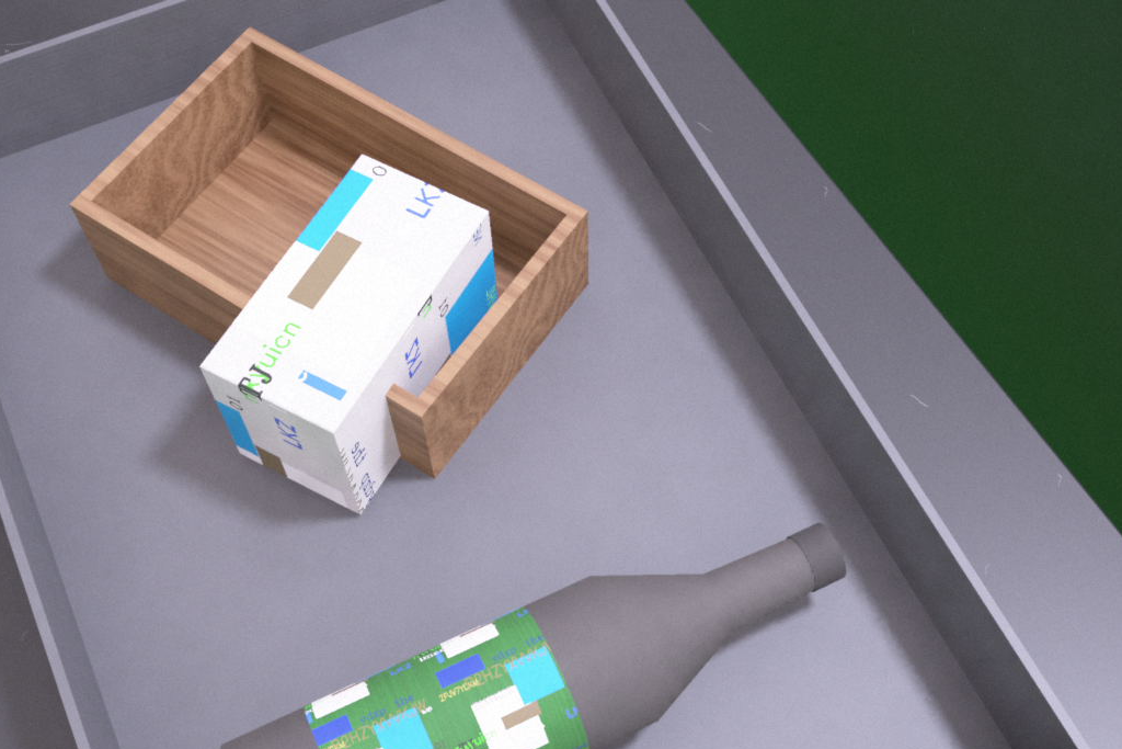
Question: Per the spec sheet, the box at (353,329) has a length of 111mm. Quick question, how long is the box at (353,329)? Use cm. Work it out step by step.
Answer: Actual size ≈ 11.1 cm (as stated)
No estimate is needed, so the answer is 11.1 cm.
